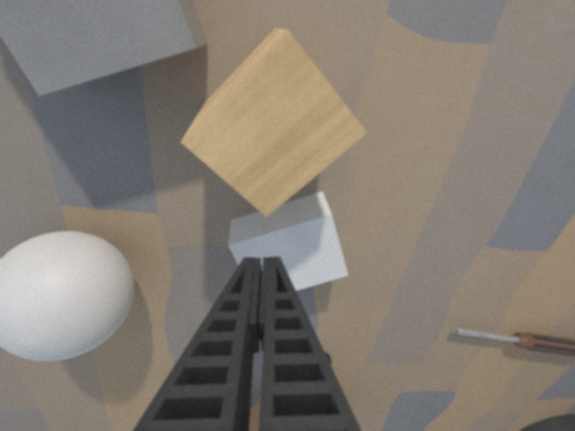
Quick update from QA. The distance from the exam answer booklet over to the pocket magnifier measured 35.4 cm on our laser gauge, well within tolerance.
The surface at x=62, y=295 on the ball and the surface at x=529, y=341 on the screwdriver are 28.9 cm apart.
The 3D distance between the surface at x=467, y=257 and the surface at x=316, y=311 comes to 10 cm.
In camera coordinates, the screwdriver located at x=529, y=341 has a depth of 23.1 cm.
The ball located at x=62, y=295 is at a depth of 12.3 cm.
